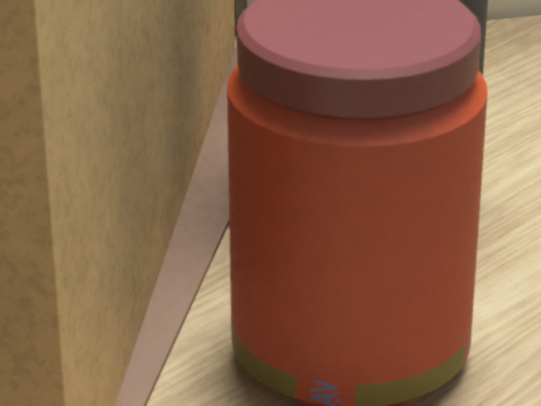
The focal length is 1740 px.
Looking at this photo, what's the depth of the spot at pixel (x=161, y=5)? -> Roughly 54.1 cm.
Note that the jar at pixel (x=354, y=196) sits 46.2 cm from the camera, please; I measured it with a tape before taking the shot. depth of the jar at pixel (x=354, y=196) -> 46.2 cm.
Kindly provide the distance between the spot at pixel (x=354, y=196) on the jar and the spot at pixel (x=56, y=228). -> Roughly 8.7 cm.
